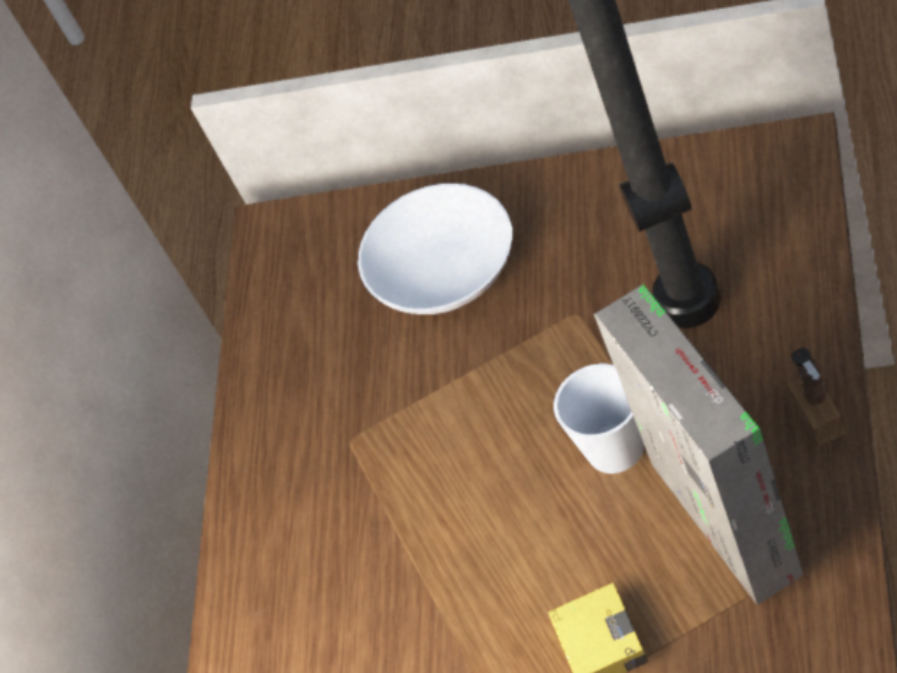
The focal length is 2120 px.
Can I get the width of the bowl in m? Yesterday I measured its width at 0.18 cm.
About 0.18 m, going by the photo. Is 0.18 cm a typo?

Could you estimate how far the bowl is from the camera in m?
2.44 m.

